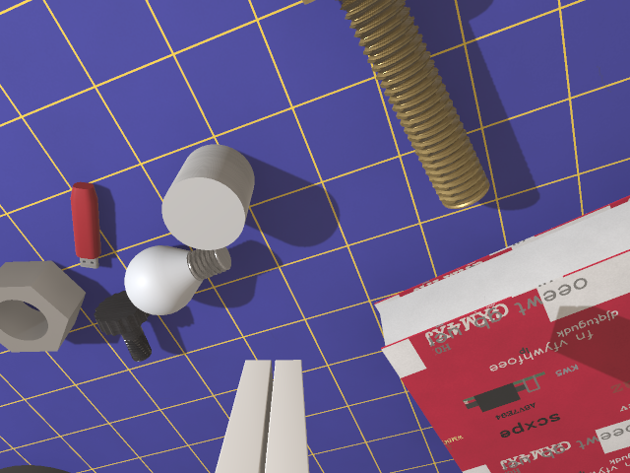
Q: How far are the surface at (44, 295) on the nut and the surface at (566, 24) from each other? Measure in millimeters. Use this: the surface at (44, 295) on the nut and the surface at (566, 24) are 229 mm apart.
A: The 3D distance between the surface at (44, 295) on the nut and the surface at (566, 24) comes to 229 mm.
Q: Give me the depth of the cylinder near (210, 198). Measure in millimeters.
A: Measured from the camera, the cylinder near (210, 198) is 174 mm away.
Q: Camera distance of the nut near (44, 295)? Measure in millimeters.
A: The depth of the nut near (44, 295) is 213 mm.
